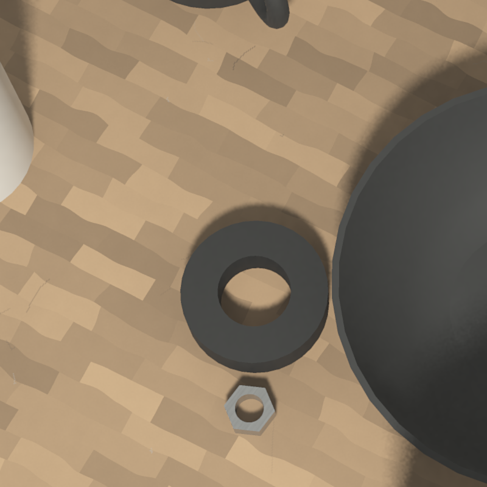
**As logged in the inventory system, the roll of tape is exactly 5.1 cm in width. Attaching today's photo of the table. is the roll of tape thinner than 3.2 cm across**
no

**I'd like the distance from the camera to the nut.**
59.9 cm.

